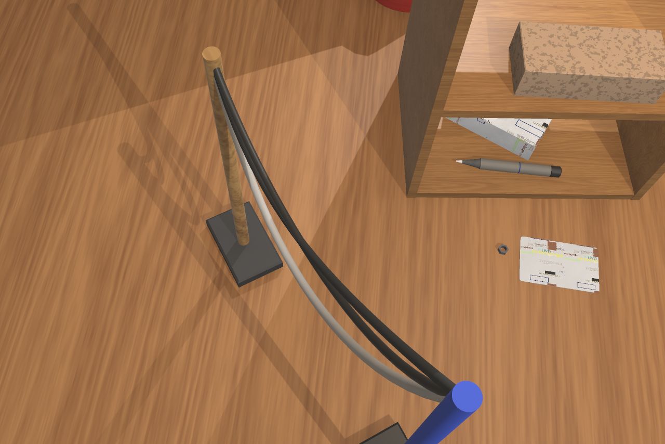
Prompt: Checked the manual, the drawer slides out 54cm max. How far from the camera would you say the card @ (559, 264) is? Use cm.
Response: 73cm

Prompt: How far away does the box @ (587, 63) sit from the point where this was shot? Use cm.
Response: 60.2cm

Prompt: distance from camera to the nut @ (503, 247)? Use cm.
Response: 73.5cm

